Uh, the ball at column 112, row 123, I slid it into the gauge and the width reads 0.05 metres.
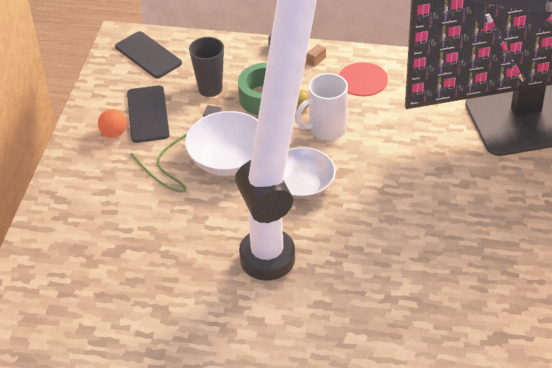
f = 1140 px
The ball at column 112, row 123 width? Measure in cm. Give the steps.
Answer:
Real span = 5.0 cm (given)
Answer: 5.0 cm
